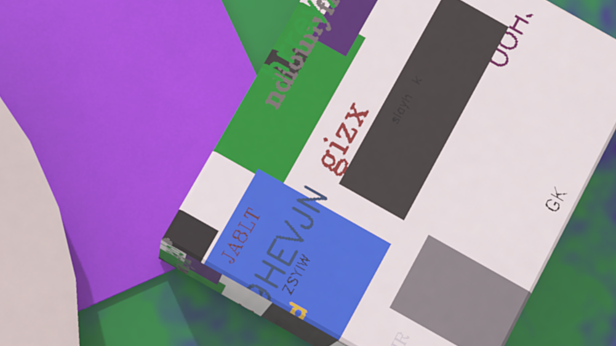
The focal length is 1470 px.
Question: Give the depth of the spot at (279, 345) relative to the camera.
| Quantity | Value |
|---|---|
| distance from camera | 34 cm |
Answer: 34 cm

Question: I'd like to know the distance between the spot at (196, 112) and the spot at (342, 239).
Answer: 5.4 cm

